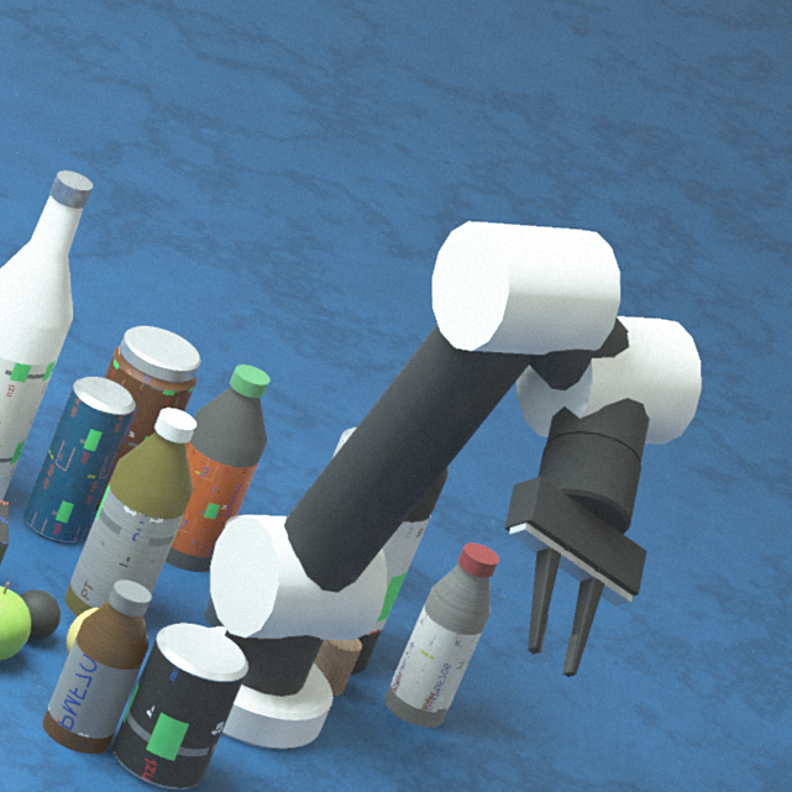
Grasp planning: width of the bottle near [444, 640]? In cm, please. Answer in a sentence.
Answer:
The true width of the bottle near [444, 640] is 5 cm.
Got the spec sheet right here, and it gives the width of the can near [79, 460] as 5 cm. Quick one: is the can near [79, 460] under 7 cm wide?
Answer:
Yes.
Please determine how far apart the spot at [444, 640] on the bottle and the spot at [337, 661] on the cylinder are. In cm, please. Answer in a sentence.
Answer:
The 3D distance between the spot at [444, 640] on the bottle and the spot at [337, 661] on the cylinder comes to 8 cm.
